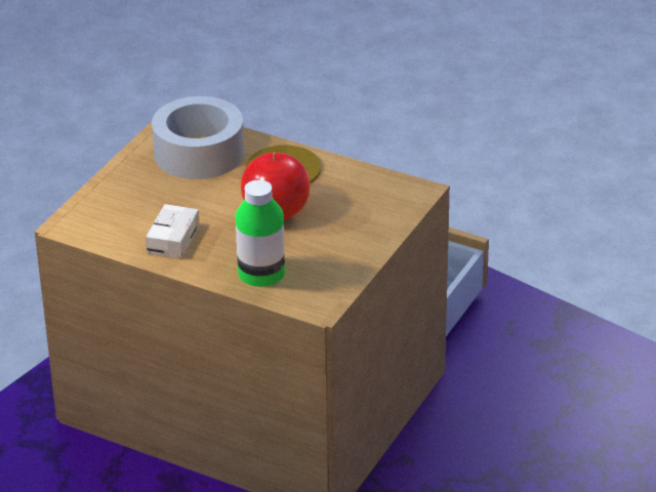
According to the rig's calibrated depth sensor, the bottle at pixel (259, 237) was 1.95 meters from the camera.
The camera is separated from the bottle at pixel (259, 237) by 1.95 meters.
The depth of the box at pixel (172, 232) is 2.02 meters.
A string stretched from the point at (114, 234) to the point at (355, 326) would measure 0.25 meters.
